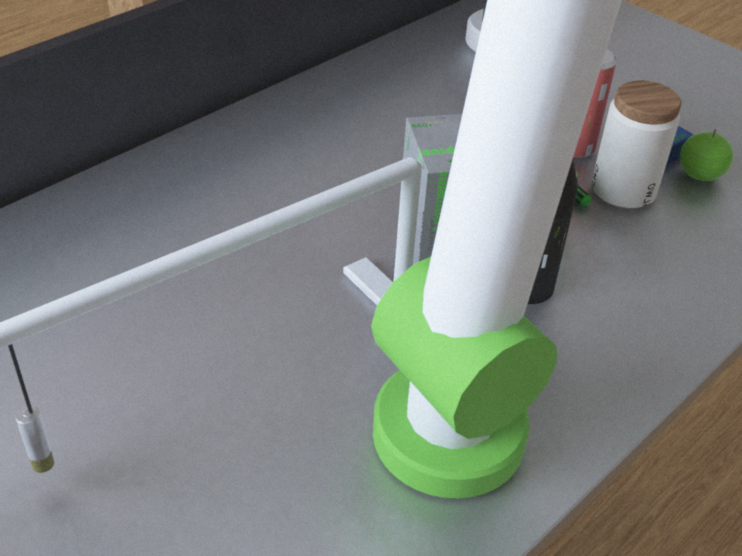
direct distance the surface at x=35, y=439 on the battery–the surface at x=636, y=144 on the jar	70 cm
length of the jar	14.7 cm
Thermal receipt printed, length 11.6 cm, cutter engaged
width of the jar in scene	7.6 cm
